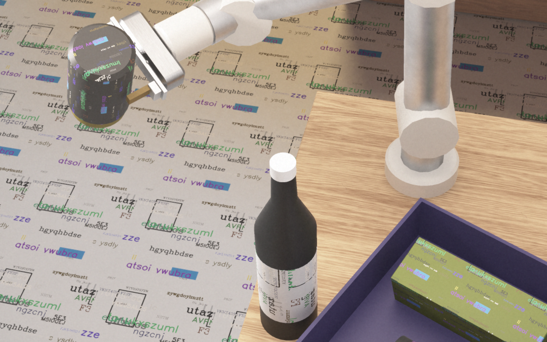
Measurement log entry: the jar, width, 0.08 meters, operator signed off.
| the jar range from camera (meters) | 1.33 |
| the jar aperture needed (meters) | 0.08 |
